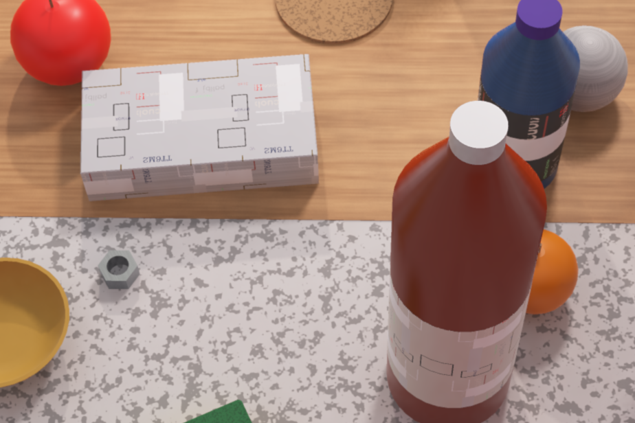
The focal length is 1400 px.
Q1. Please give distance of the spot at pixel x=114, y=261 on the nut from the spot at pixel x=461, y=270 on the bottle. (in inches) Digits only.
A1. 13.9

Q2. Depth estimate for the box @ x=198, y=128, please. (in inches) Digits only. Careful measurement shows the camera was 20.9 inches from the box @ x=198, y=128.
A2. 20.9

